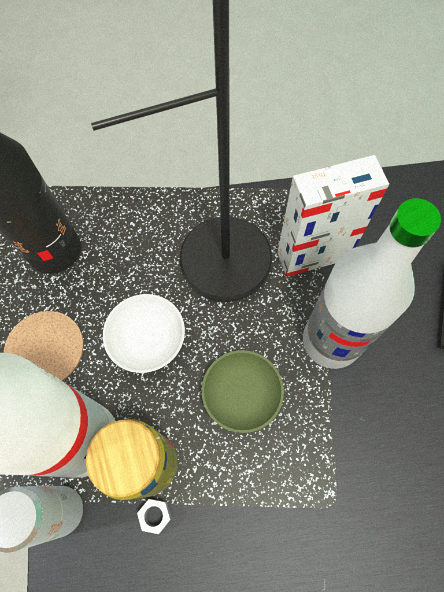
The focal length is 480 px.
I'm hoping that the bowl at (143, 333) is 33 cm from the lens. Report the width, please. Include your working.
Distance ≈ 58.9 cm
Edges: (103, 333), (184, 333)
Size in the image = 184 − 103 = 81 px
Actual size = distance × size in the image / focal length = 58.9 × 81 / 480 = 9.9 cm
